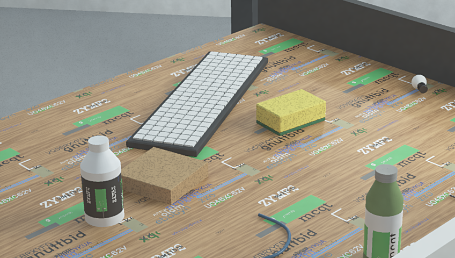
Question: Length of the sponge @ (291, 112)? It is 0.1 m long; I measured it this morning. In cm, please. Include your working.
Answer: Physical size ≈ 10.0 cm (your figure)
No estimate is needed, so the answer is 10.0 cm.
